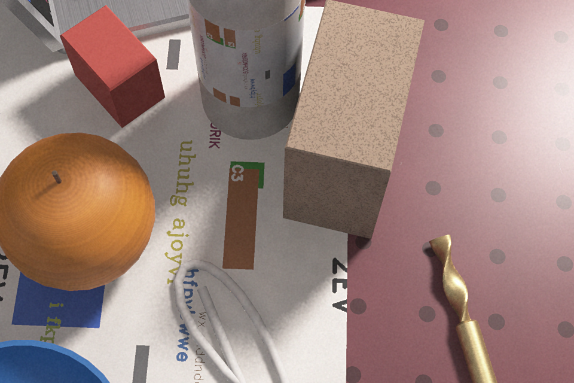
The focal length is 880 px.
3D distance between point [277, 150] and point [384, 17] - 11.1 cm
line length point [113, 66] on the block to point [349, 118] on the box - 14.7 cm
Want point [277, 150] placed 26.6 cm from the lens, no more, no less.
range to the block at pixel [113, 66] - 49.1 cm
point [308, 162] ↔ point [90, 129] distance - 16.2 cm
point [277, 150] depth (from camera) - 52.3 cm
